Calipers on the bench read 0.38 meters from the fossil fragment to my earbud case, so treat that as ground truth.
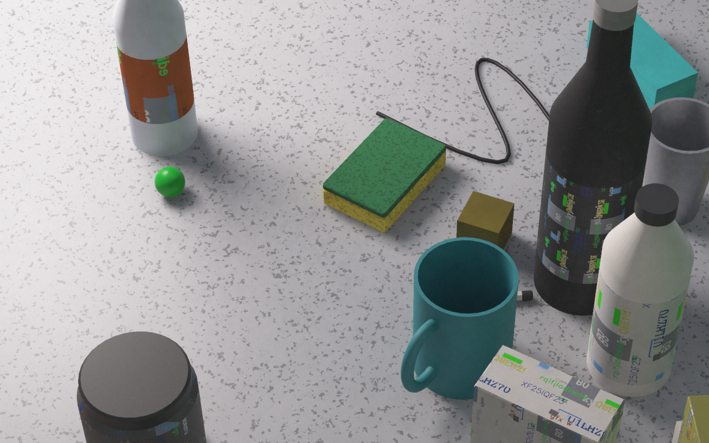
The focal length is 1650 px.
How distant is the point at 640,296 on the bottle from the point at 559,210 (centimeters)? 10.6
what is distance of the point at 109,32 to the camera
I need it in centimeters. 158.4
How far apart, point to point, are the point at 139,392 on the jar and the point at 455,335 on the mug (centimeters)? 23.7
